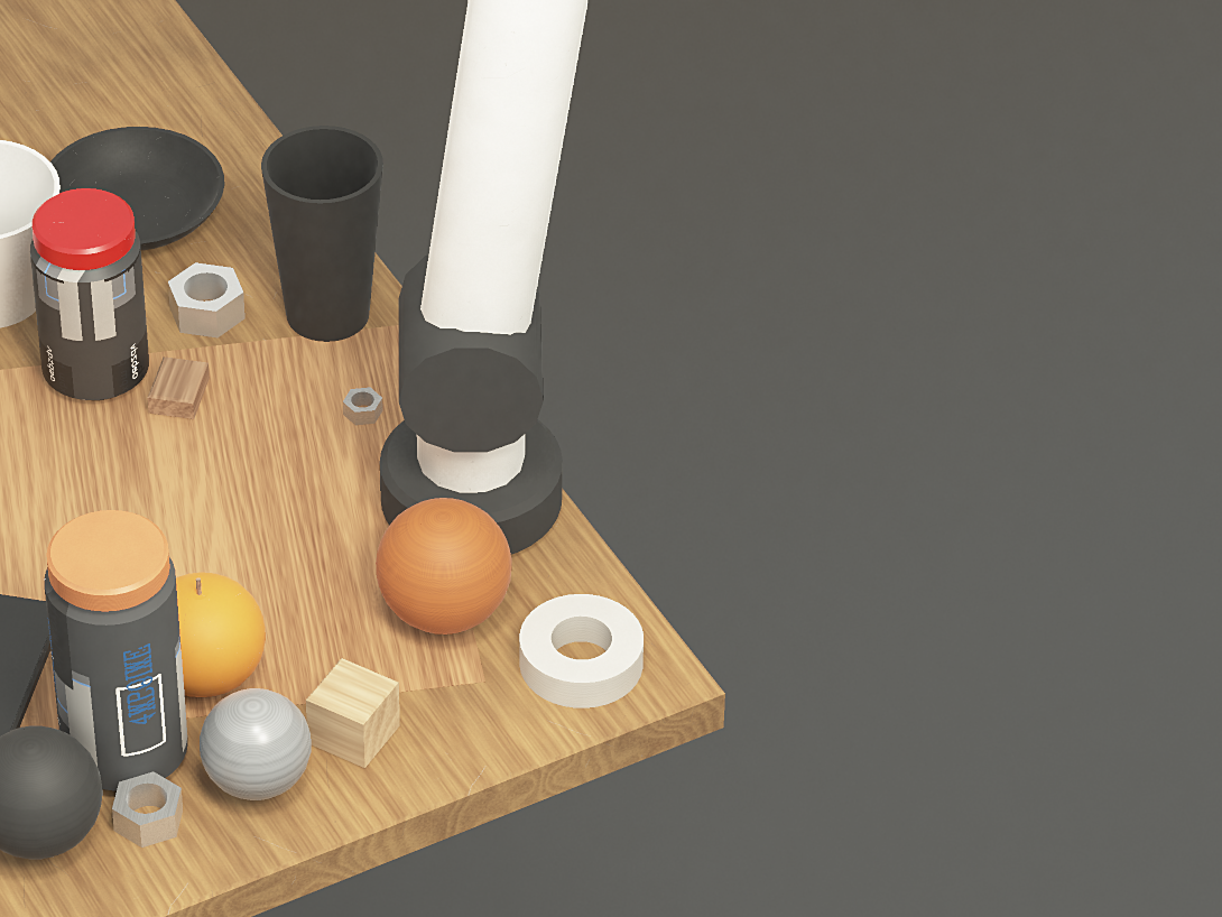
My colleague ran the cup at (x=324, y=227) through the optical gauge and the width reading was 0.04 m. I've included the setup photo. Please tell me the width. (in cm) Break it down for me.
True size ≈ 4.0 cm (from the question)
So the width is 4.0 cm.
